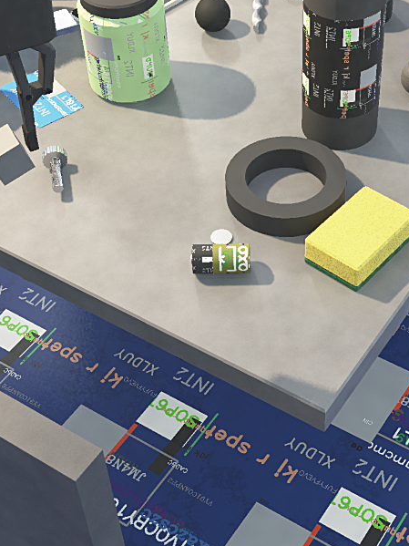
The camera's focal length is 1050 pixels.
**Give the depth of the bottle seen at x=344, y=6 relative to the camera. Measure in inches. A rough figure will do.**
36 inches.

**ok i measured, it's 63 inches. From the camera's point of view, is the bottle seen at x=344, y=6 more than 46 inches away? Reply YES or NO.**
YES.

